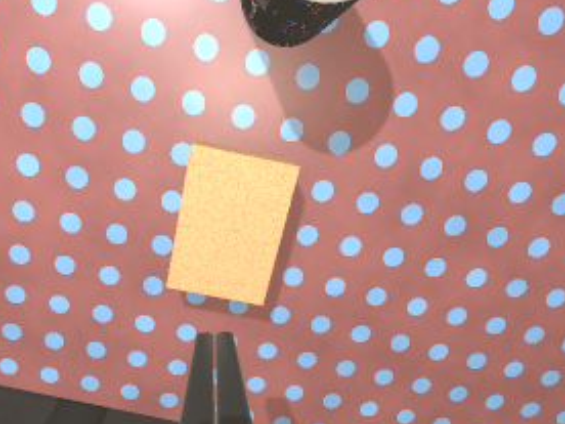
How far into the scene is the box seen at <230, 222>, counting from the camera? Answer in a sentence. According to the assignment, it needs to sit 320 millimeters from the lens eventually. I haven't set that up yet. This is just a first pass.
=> Seen from the camera, the box seen at <230, 222> lies at a depth of 267 millimeters.
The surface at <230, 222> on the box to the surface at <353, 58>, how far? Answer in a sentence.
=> In the real scene, the surface at <230, 222> on the box and the surface at <353, 58> are separated by 149 millimeters, point to point.
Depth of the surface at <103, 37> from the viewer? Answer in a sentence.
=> The surface at <103, 37> has a depth from the camera of 272 millimeters.
